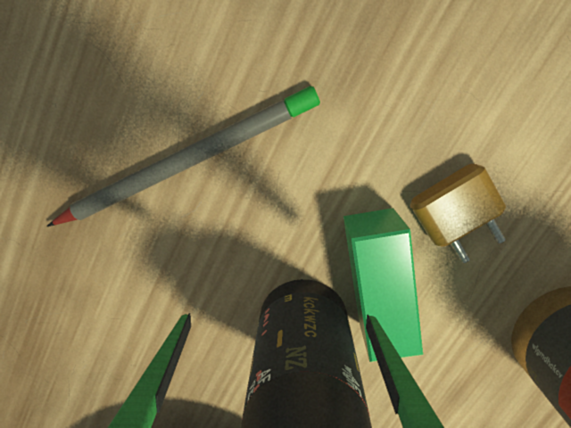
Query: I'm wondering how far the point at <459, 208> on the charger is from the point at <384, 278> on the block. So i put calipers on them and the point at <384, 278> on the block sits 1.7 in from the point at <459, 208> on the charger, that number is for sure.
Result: 1.7 in, going by the figure you gave.
